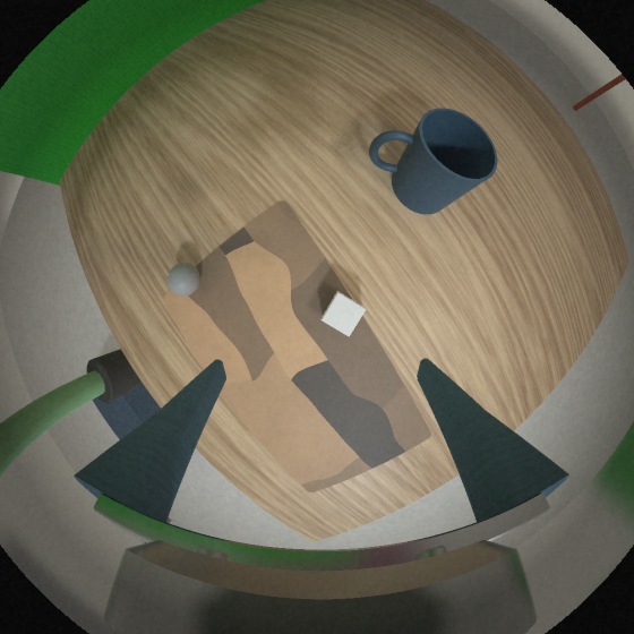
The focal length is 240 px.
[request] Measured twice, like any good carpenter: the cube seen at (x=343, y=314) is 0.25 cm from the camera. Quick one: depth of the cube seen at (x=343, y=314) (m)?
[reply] About 0.251 m, going by the photo. Is 0.25 cm a typo?
